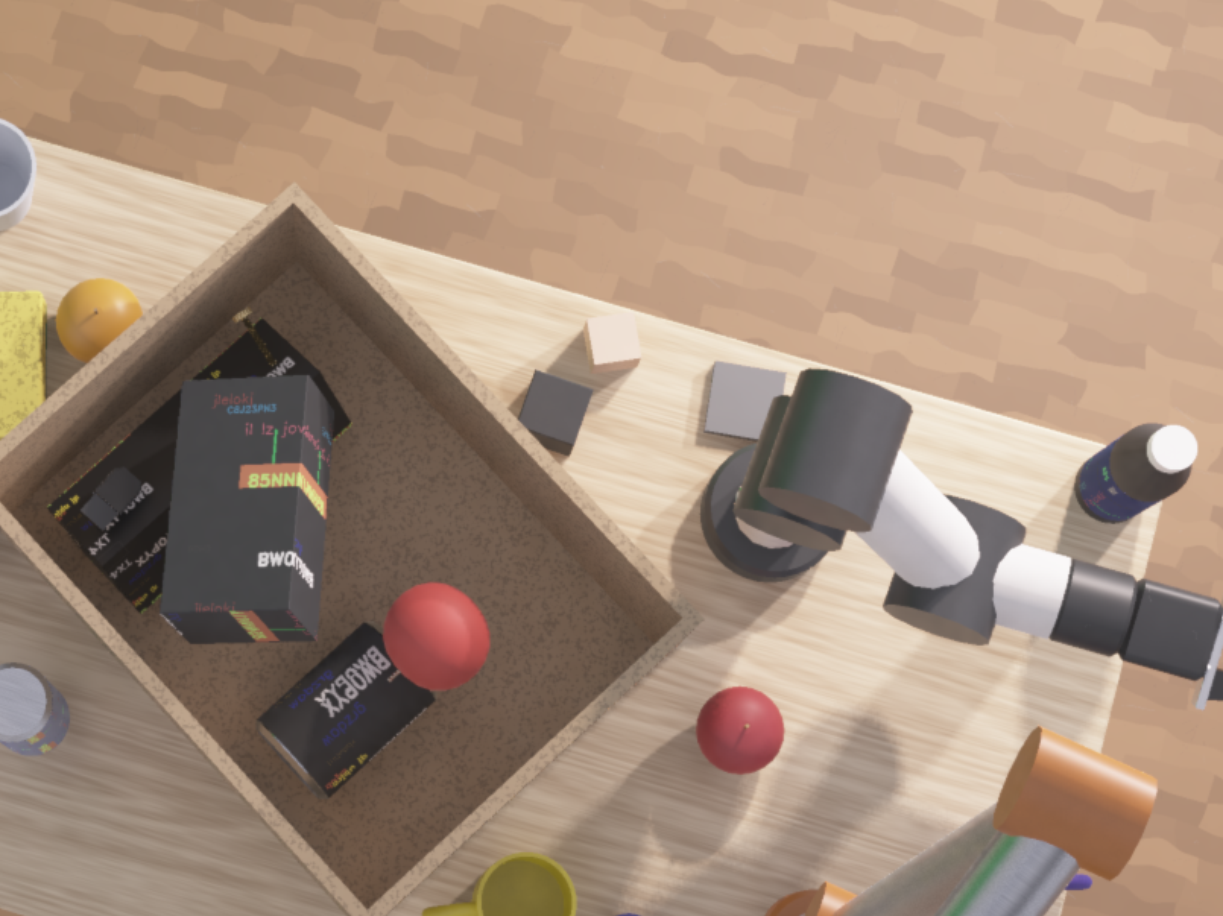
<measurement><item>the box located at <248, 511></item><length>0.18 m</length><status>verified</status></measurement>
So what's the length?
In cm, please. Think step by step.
Actual span = 18.0 cm (as stated)
There's nothing to calculate: the length is 18.0 cm.
